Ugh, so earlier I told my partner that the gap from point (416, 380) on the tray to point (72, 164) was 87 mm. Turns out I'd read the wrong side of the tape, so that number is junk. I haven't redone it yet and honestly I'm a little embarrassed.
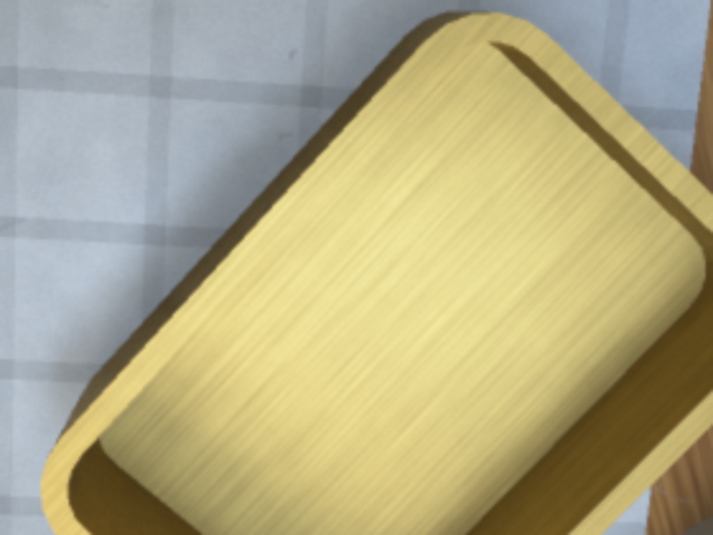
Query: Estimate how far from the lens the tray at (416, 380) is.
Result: roughly 293 mm
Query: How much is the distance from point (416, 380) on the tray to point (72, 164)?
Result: roughly 100 mm
